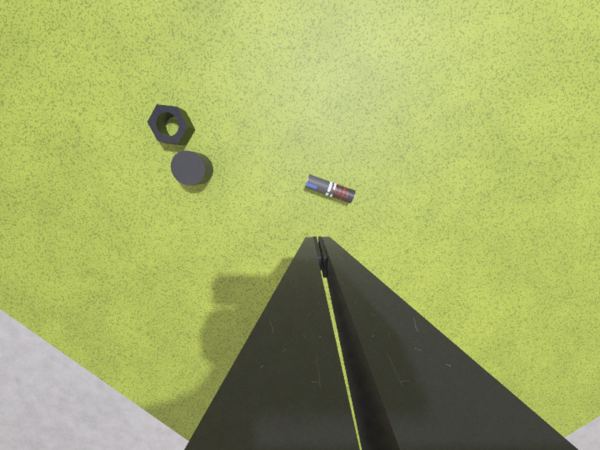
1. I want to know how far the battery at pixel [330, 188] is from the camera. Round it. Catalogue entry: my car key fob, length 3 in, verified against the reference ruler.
9 in
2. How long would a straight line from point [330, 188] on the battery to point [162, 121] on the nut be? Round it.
7 in
